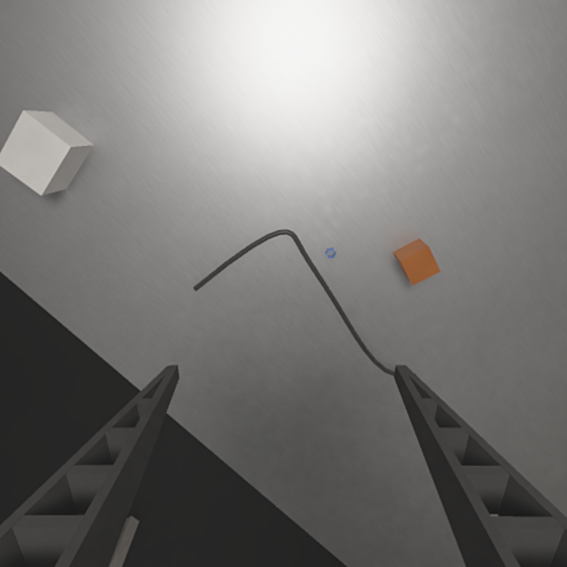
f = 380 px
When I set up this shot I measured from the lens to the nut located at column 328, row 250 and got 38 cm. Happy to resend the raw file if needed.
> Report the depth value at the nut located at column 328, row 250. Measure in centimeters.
38 cm
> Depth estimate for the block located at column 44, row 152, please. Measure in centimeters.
32 cm
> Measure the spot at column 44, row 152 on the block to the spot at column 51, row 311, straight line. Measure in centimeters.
18 cm
